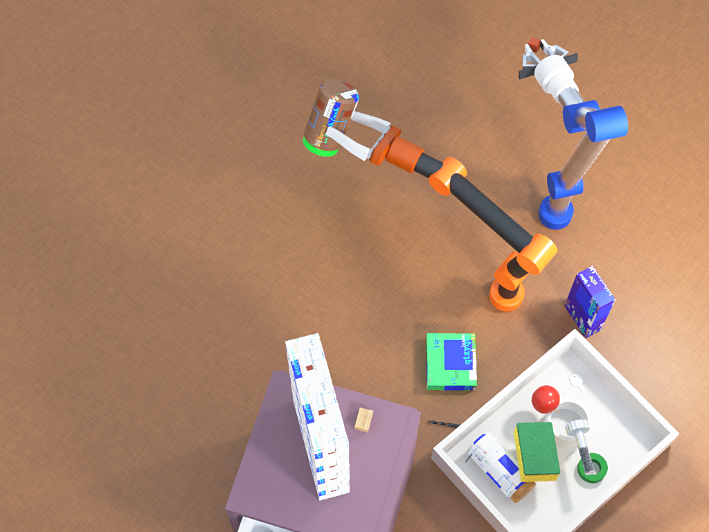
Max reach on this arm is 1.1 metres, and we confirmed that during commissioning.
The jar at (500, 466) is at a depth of 2.5 metres.
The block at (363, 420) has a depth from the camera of 2.26 metres.
